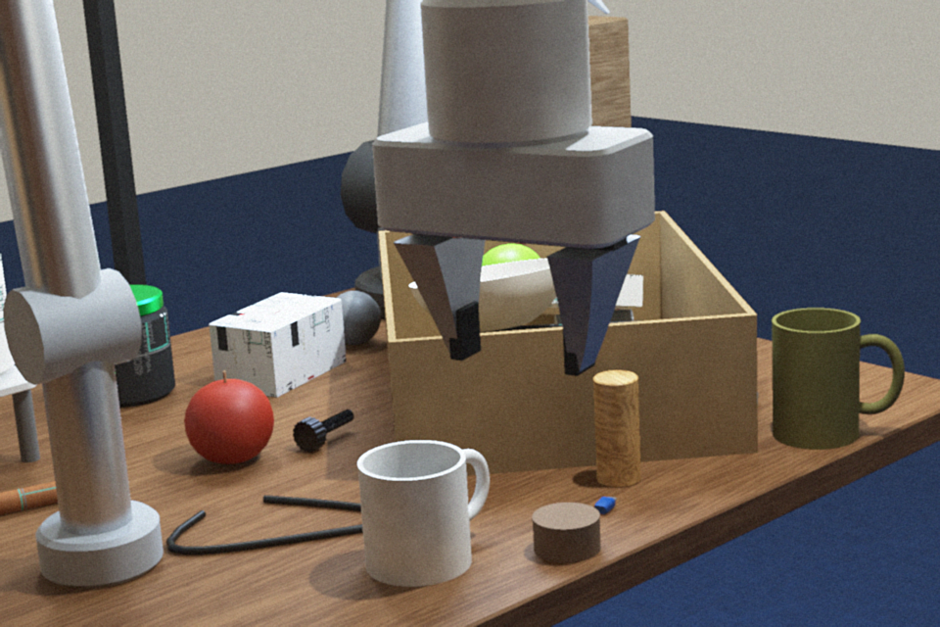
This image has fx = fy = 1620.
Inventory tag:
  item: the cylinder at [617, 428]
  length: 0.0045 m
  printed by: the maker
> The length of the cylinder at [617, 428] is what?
I think there's been a mix-up: it looks like 0.09 m, not 0.0045 m.
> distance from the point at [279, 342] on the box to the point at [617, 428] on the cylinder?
Approx. 0.41 m
